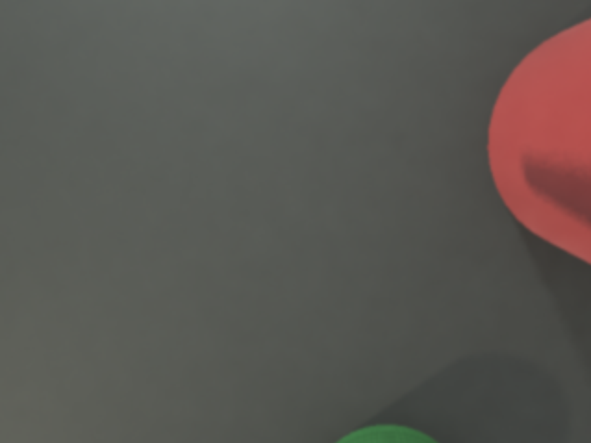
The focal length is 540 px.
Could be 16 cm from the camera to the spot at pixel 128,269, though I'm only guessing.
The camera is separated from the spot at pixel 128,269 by 19 cm.
